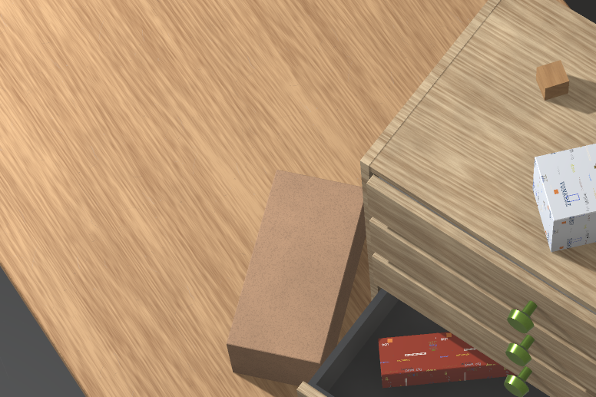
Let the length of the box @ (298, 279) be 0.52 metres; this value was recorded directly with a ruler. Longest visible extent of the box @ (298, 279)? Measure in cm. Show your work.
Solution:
Actual size = 52.0 cm (as stated)
Answer: 52.0 cm
